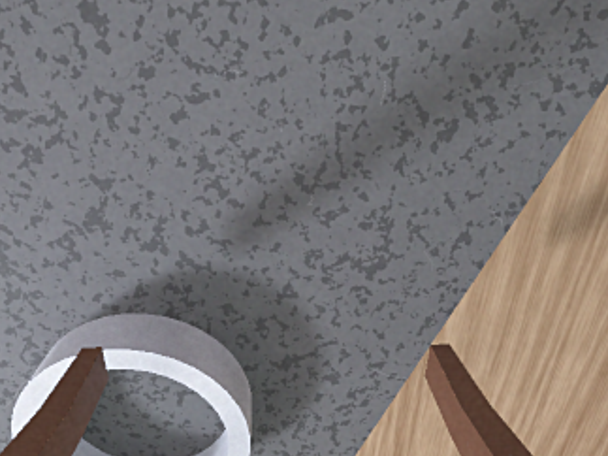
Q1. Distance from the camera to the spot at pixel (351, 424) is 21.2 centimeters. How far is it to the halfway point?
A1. 10.6 centimeters

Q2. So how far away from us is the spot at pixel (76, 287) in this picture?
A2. 17.6 centimeters

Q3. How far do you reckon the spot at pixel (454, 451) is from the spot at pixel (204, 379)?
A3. 13.4 centimeters

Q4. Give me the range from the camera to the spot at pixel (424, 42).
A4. 15.5 centimeters

